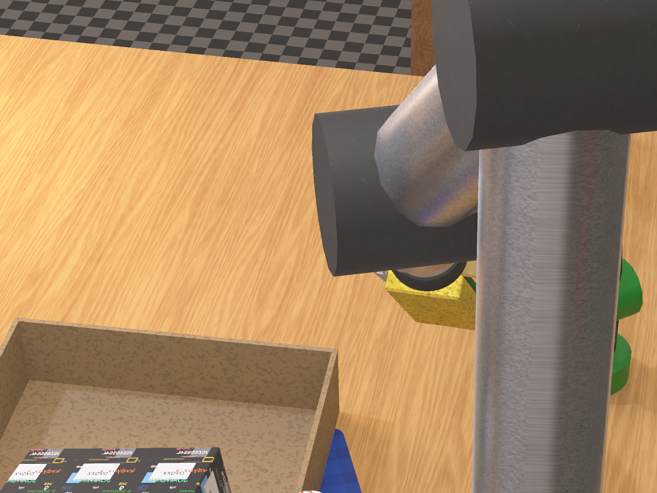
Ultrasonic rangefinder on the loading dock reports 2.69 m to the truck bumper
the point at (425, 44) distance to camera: 3.057 m
